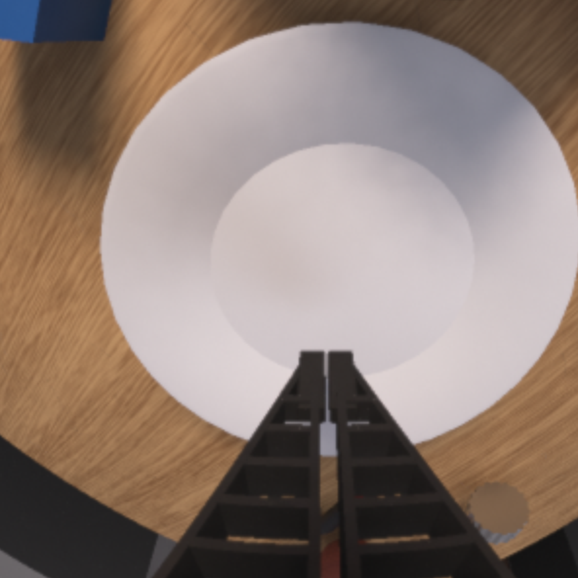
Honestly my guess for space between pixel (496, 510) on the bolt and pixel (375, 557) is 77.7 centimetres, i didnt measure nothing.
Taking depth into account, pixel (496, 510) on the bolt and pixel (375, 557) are 17.9 centimetres apart.
